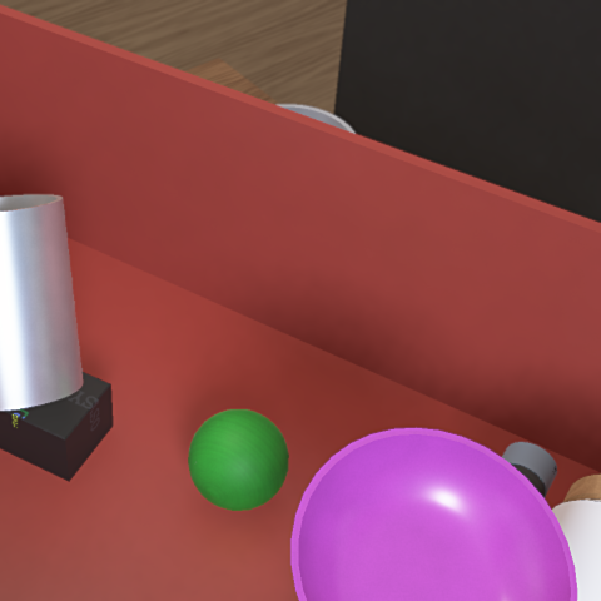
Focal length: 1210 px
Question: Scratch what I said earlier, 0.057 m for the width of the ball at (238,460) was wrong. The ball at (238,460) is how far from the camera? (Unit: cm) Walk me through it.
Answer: True span ≈ 5.5 cm
Edge pixels: (188, 460), (288, 460)
Span in the image = 288 - 188 = 100 px
Depth = focal length × true span / span in the image = 1210 × 5.5 / 100 = 66.5 cm
